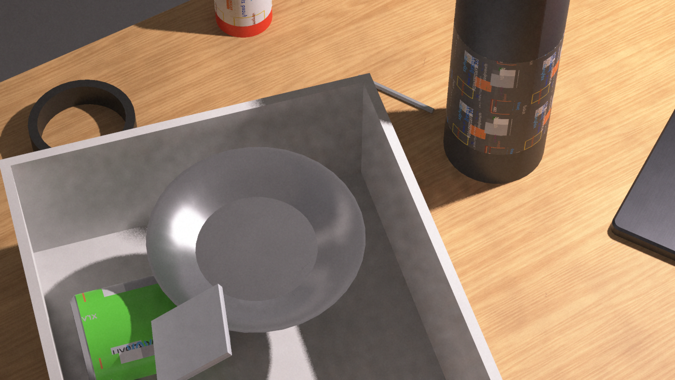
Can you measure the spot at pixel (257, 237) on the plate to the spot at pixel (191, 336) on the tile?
11.4 centimetres.
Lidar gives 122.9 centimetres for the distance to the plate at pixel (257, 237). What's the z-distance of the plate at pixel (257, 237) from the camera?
122.9 centimetres.
